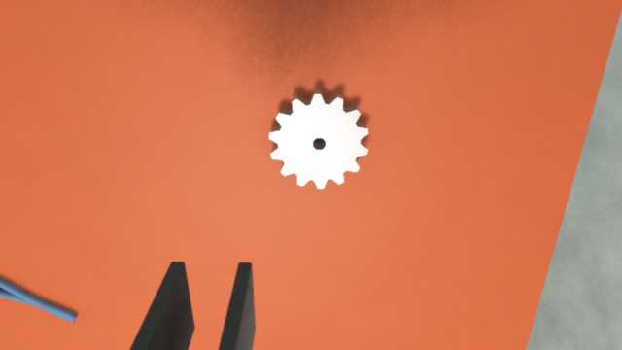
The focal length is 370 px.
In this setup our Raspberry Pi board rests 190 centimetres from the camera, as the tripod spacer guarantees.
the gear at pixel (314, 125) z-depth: 16.1 centimetres
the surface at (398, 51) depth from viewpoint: 15.6 centimetres
